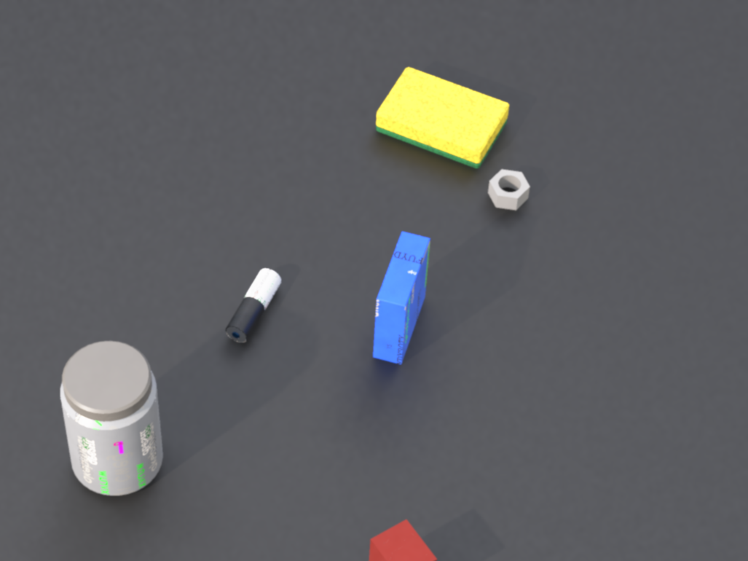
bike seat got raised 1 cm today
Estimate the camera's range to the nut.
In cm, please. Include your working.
Real span ~ 3.6 cm
Edge pixels: (488, 186), (528, 192)
Span in pixels = sqrt((528 - 488)**2 + (192 - 186)**2) = 40 px
Focal length ~ 1920 px
Depth = focal length * real span / span in pixels = 1920 * 3.6 / 40 = 172.8 cm
